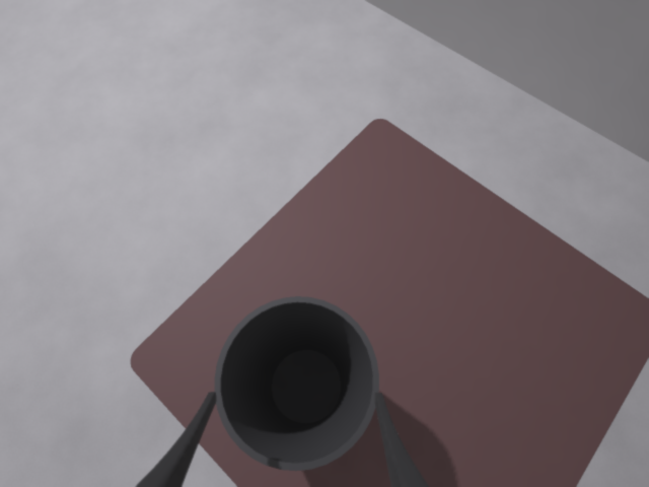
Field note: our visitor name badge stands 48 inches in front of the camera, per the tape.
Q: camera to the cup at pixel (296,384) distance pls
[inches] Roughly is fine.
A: Somewhere near 11 inches.
